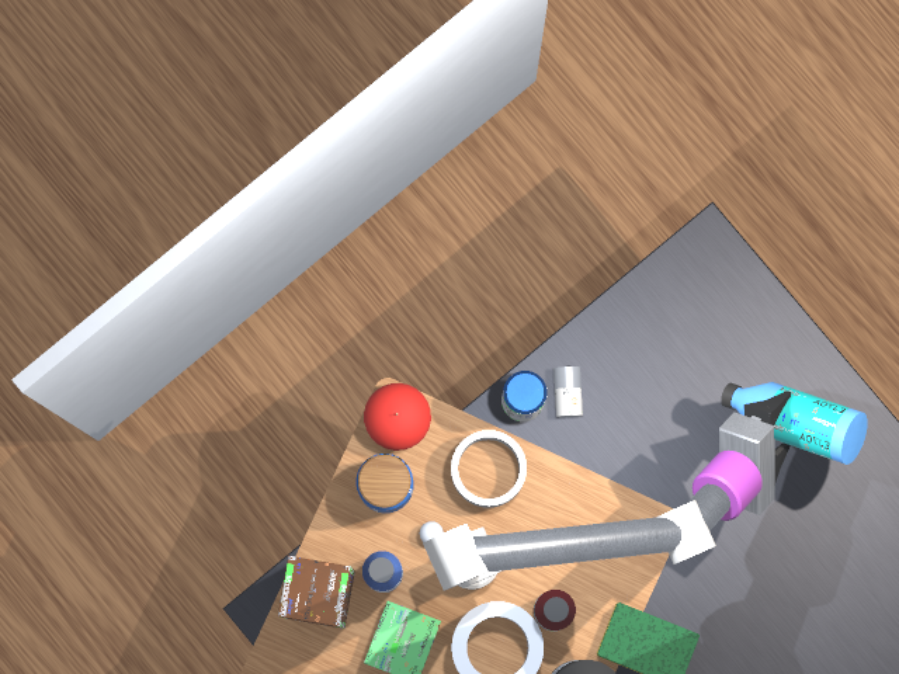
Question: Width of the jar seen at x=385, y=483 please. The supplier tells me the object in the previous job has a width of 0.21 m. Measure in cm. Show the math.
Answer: Depth ≈ 401.9 cm
Endpoints: (360, 495), (410, 470)
Apparent span = sqrt((410 - 360)^2 + (495 - 470)^2) = 56 px
Focal length ≈ 3320 px
Real span = depth * apparent span / focal length = 401.9 * 56 / 3320 = 6.8 cm
